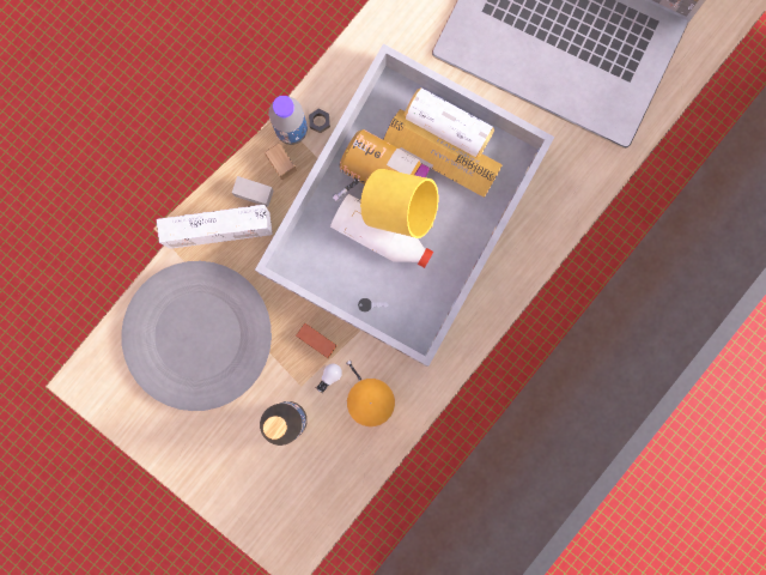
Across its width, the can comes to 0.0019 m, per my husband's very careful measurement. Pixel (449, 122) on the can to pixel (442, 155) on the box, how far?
They're about 0.06 m apart.
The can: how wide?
That 0.0019 m doesn't fit this picture. I'd estimate 0.05 m.
